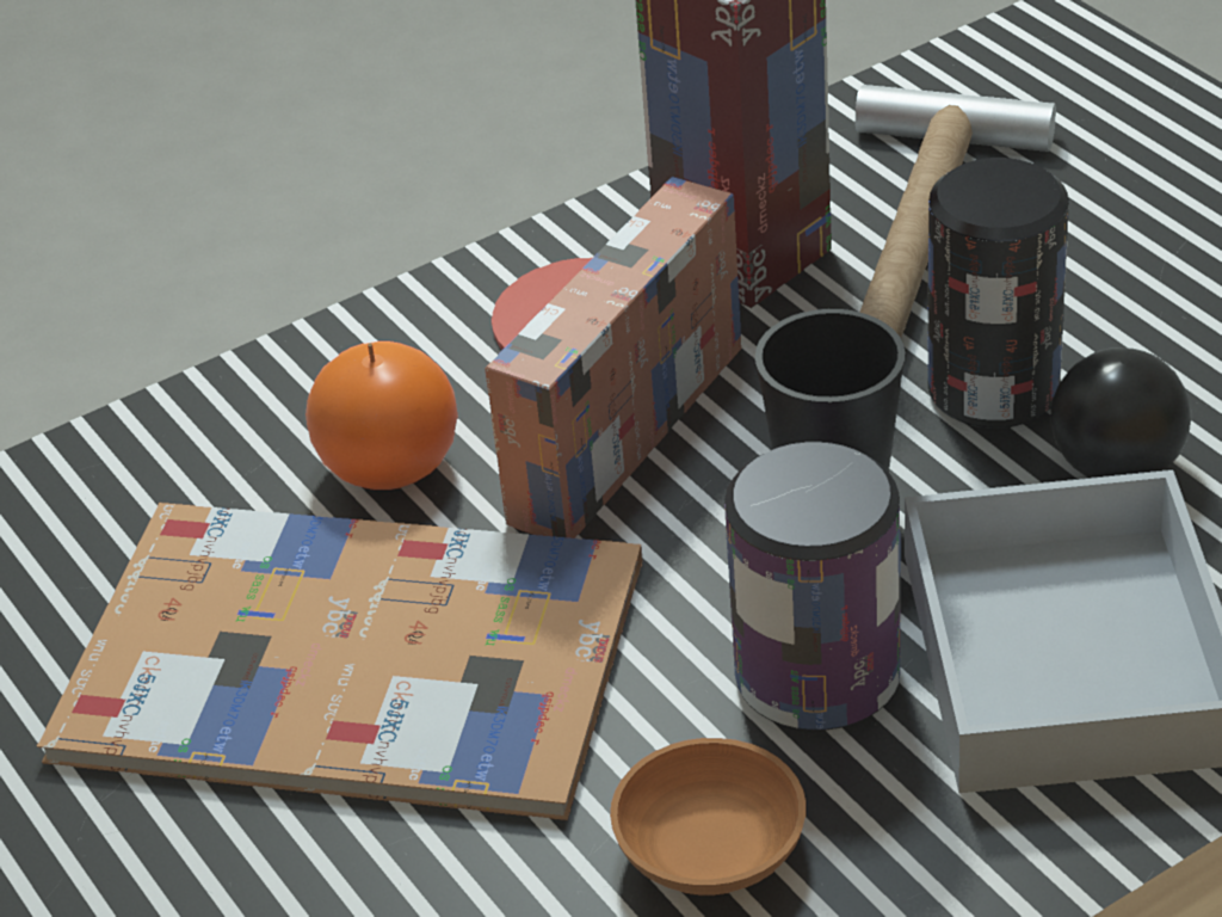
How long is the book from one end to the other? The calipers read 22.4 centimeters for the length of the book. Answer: 22.4 centimeters
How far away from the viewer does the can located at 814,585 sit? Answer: 100.3 centimeters
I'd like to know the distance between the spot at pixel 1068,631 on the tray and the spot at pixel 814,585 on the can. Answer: 14.3 centimeters
